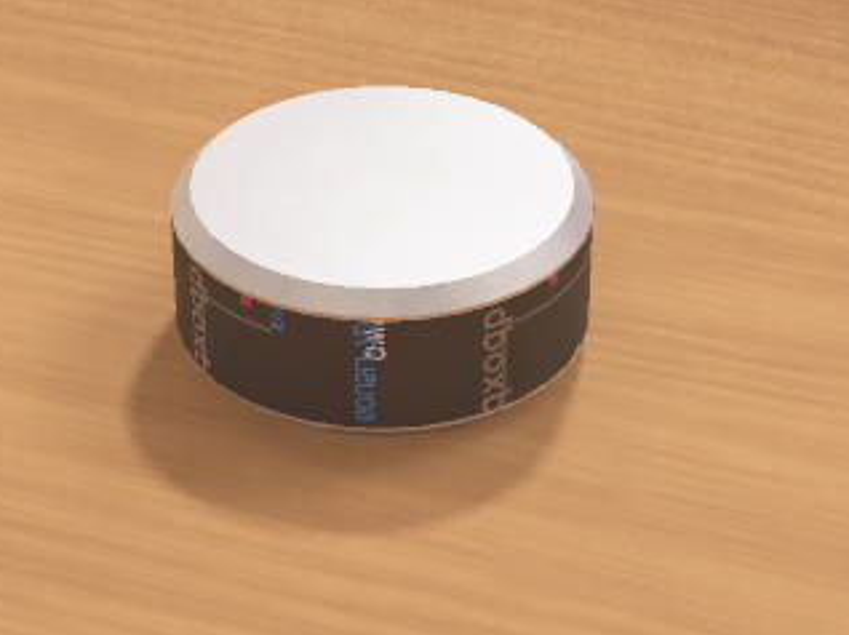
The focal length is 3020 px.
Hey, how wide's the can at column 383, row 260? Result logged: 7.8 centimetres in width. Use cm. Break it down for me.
Physical span = 7.8 cm (as stated)
No estimate is needed, so the answer is 7.8 cm.
